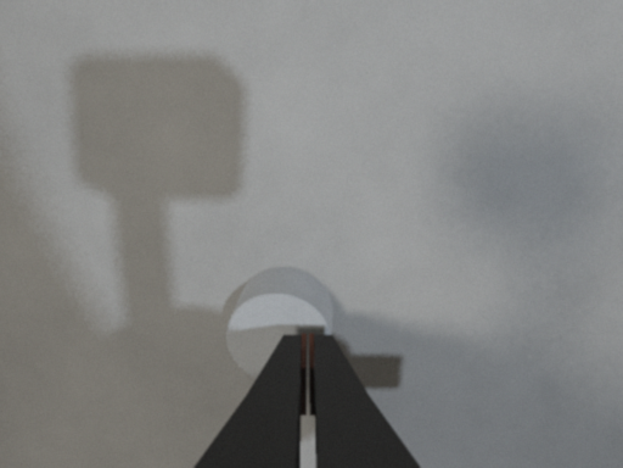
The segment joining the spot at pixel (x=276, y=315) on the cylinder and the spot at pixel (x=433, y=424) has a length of 10 centimeters.
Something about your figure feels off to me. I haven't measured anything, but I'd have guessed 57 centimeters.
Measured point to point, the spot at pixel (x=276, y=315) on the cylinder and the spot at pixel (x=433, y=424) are 10 centimeters apart.
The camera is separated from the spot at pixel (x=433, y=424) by 21 centimeters.
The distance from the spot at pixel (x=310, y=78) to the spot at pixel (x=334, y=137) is 2 centimeters.
